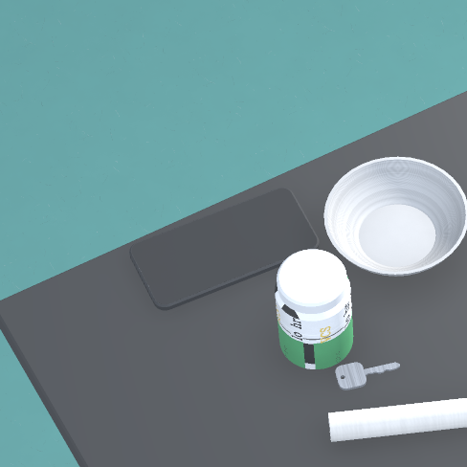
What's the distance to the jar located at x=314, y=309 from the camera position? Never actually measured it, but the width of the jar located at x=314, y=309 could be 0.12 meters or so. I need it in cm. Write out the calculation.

Physical size ≈ 6.3 cm
Endpoints: (277, 311), (350, 307)
Size in pixels = √((350 - 277)² + (311 - 307)²) = 73 px
Focal length ≈ 2900 px
Depth = focal length × physical size / size in pixels = 2900 × 6.3 / 73 = 250.3 cm
